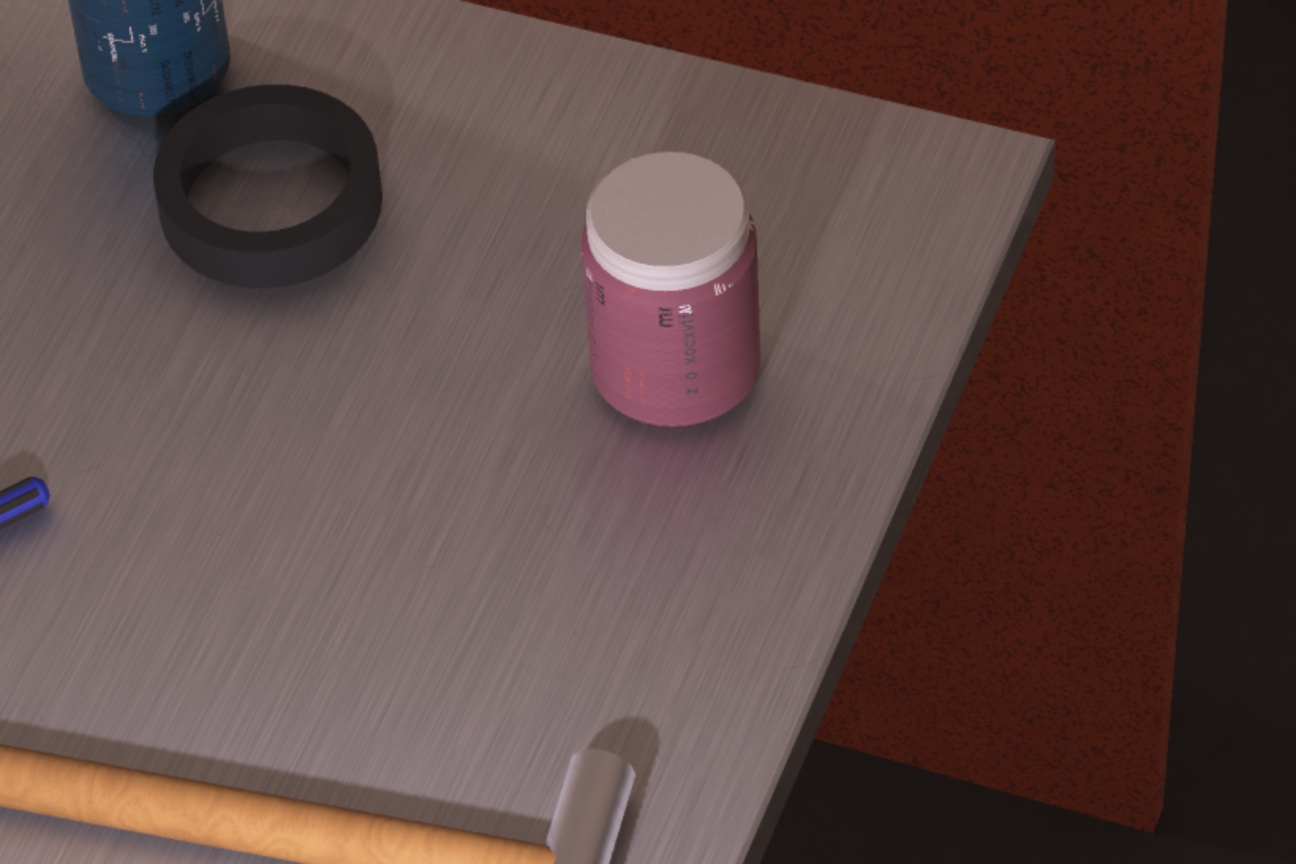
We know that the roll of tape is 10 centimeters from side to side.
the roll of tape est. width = 10 centimeters.
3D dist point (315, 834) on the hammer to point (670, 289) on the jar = 28 centimeters.
